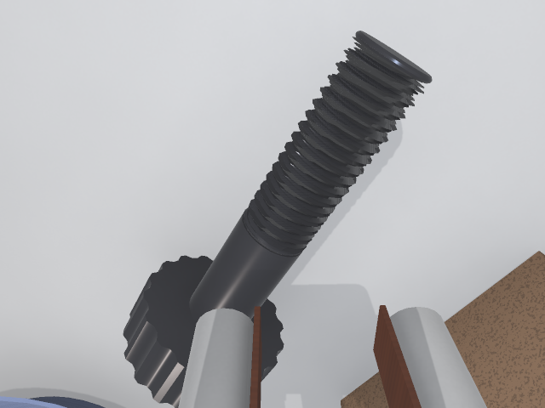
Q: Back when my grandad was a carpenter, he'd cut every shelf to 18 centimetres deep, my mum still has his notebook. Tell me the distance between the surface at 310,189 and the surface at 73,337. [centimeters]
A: 14.1
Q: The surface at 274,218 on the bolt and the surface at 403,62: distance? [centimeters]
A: 4.5
